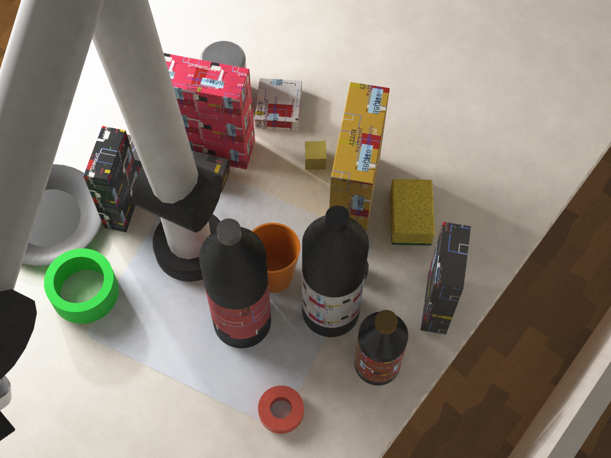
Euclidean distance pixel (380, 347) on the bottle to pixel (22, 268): 23.2 inches.
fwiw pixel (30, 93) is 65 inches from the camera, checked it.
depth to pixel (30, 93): 65 inches.
